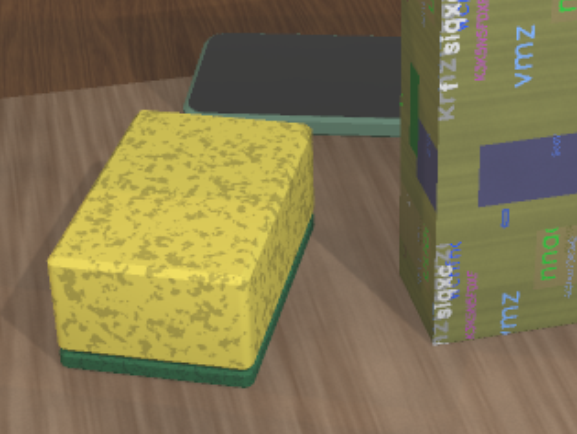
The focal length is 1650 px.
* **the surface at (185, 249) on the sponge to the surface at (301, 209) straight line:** 2.6 inches
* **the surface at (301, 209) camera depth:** 21.2 inches
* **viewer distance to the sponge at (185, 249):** 19 inches
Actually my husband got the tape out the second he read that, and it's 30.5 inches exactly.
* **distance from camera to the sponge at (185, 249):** 30.5 inches
